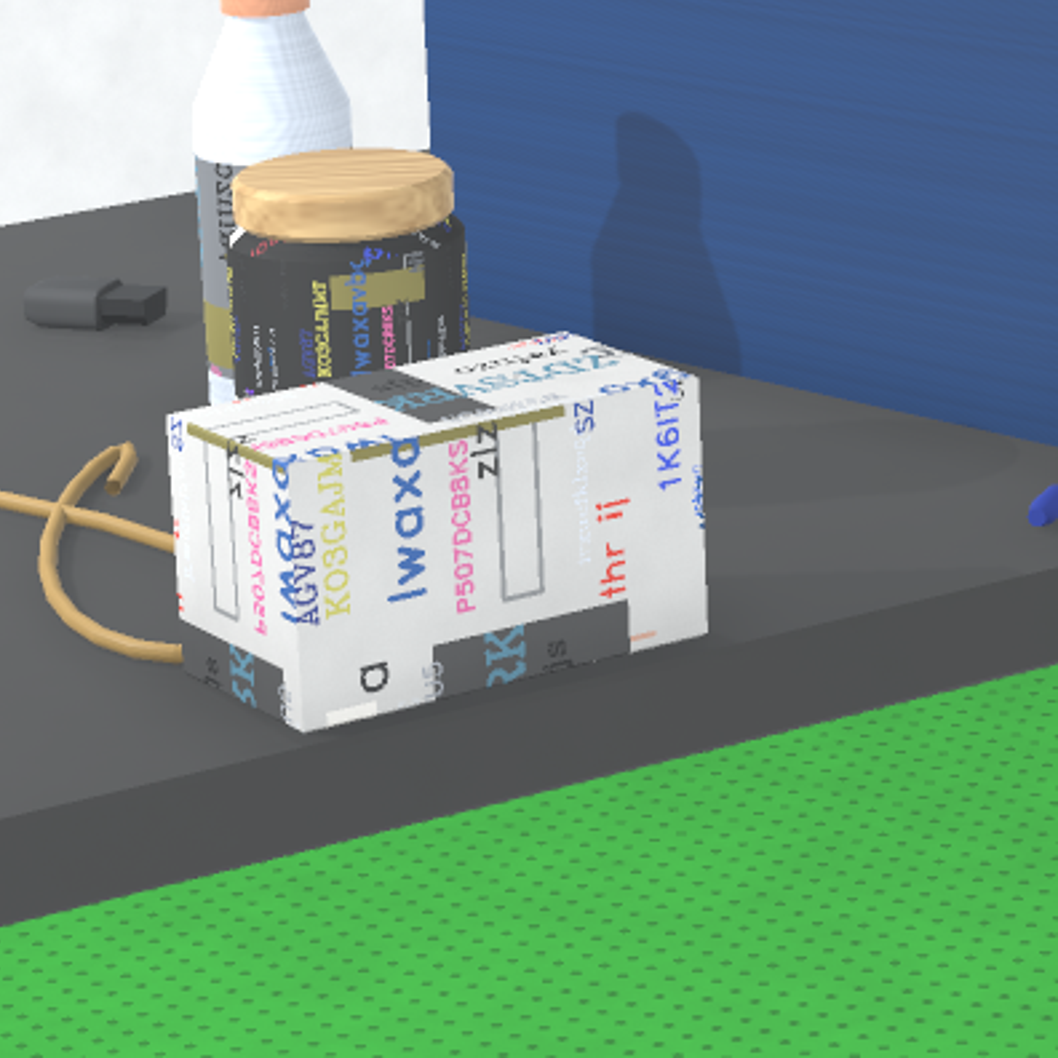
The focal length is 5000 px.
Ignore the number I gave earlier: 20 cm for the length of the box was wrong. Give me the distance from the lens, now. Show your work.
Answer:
Real size ≈ 15.1 cm
Endpoints: (180, 585), (700, 476)
Size in pixels = √((700 - 180)² + (585 - 476)²) = 531 px
Distance = focal length · real size / size in pixels = 5000 · 15.1 / 531 = 142.2 cm
